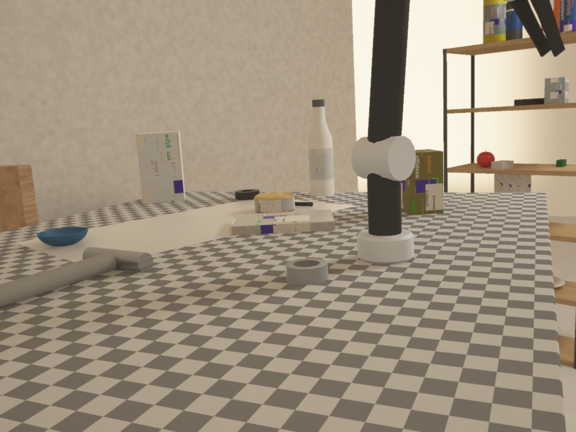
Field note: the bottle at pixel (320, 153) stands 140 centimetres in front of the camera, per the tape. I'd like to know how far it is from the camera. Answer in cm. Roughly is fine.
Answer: Measured from the camera, the bottle at pixel (320, 153) is 140 centimetres away.
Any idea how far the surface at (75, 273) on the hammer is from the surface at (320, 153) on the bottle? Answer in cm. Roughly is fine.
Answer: From the surface at (75, 273) on the hammer to the surface at (320, 153) on the bottle it is 79 centimetres.
